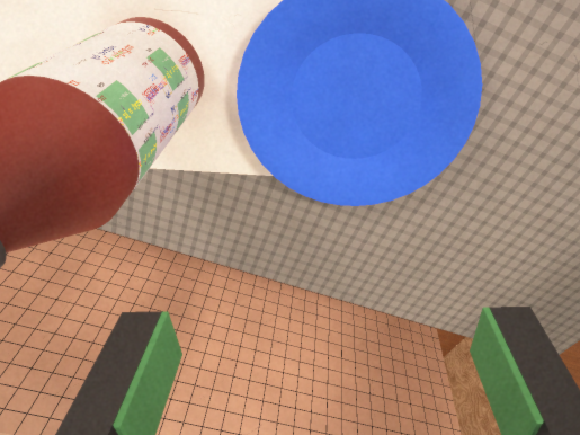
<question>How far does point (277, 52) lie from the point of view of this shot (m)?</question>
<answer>About 0.243 metres.</answer>
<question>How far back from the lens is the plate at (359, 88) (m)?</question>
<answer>About 0.259 metres.</answer>
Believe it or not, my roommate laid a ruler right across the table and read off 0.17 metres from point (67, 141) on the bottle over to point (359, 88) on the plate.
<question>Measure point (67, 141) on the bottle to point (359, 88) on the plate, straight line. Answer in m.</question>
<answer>0.17 metres.</answer>
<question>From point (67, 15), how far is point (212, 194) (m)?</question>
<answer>About 0.148 metres.</answer>
